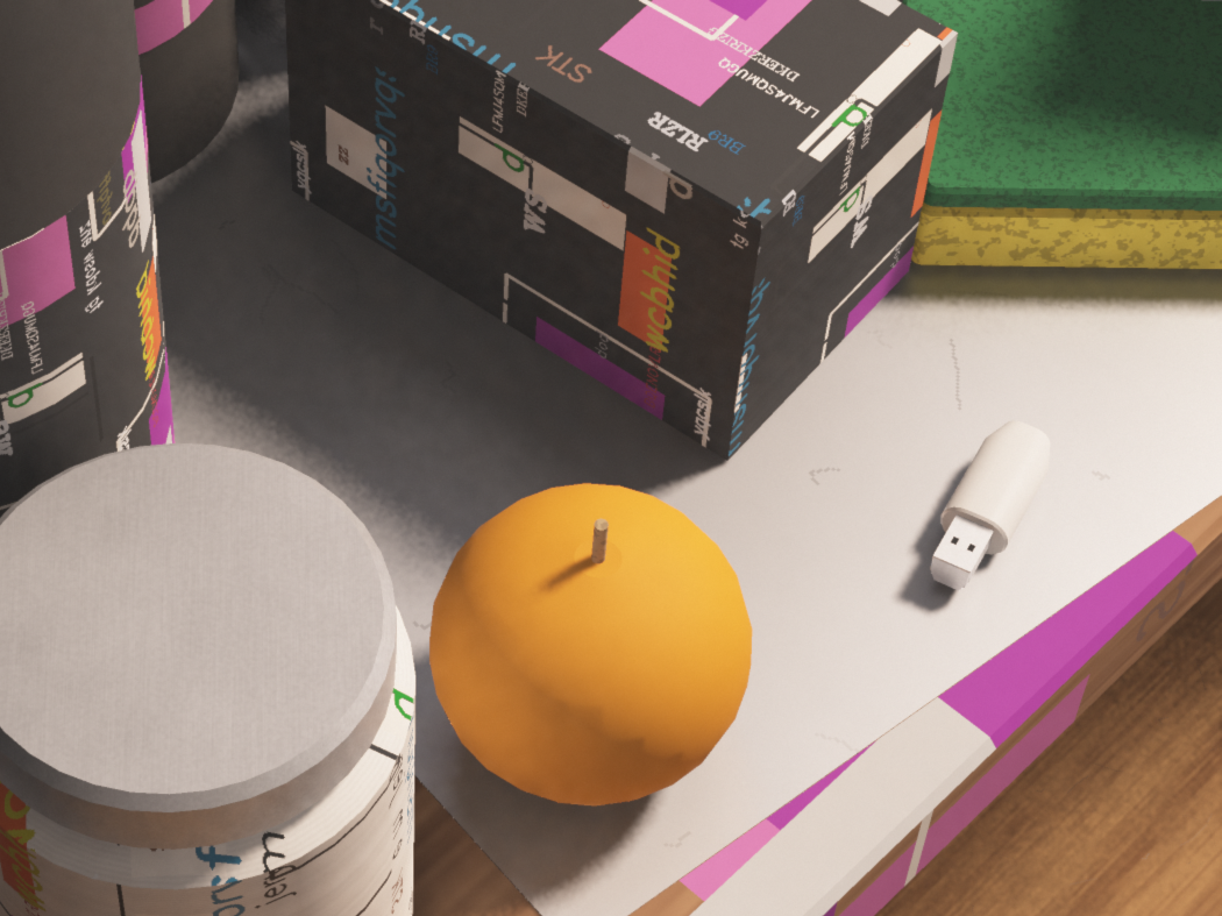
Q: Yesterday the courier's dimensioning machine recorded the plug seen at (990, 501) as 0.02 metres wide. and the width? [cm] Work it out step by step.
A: Real size ≈ 2.0 cm (your figure)
So the width is 2.0 cm.
